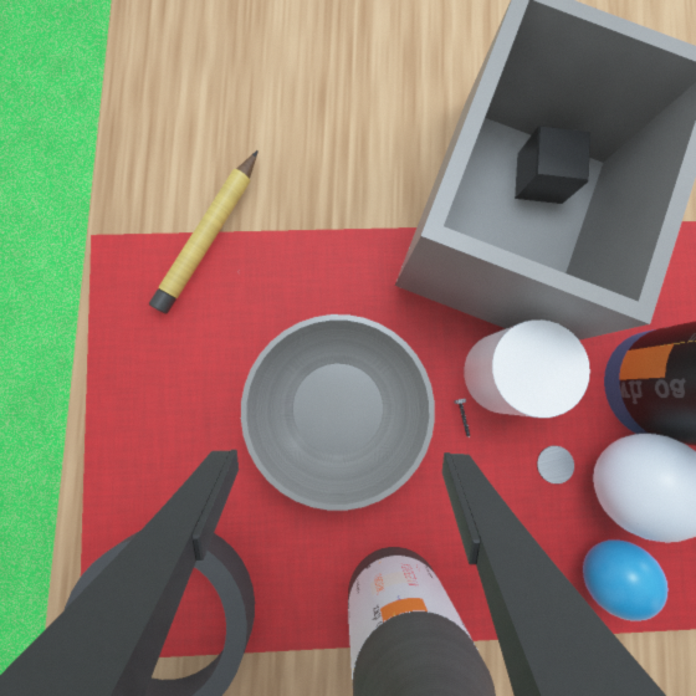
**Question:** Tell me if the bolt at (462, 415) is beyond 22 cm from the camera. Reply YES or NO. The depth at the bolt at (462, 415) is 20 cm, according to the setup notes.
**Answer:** NO

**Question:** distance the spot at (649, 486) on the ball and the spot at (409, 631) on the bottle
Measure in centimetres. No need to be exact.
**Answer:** 11 cm

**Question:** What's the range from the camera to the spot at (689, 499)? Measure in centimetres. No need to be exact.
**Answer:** 16 cm

